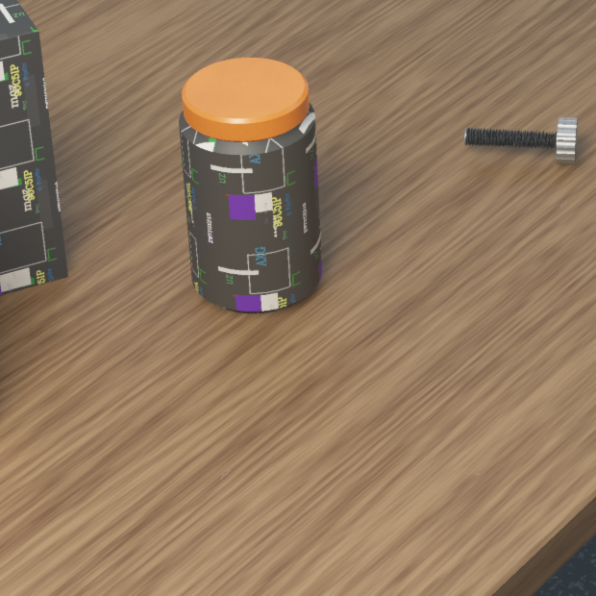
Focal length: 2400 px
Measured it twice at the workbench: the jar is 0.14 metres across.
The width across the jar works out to 0.14 metres.
